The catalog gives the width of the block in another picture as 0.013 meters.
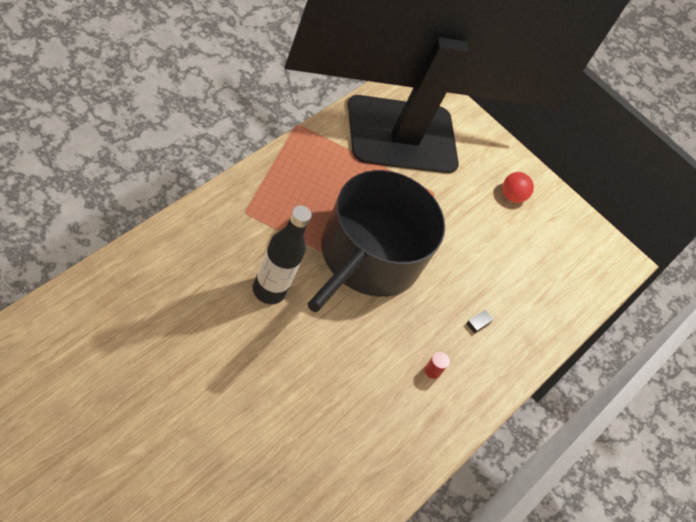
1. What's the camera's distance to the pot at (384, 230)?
approx. 2.1 meters
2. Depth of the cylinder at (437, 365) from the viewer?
approx. 1.9 meters
